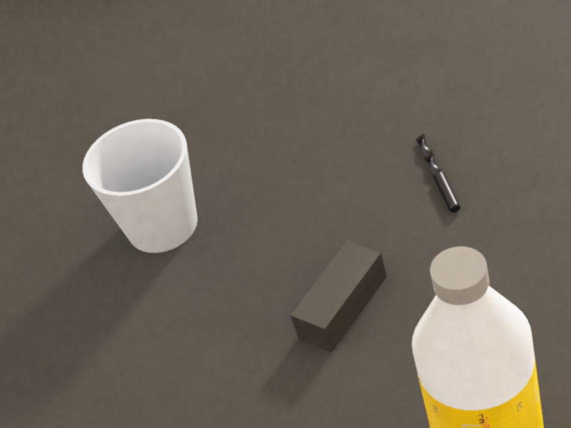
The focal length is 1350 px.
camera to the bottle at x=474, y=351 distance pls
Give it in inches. Approx. 28.5 inches.
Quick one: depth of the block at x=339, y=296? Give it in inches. Approx. 37.4 inches.
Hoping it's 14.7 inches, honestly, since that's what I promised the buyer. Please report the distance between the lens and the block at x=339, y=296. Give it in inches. Approx. 37.4 inches.
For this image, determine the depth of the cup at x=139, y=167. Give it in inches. Approx. 42.1 inches.
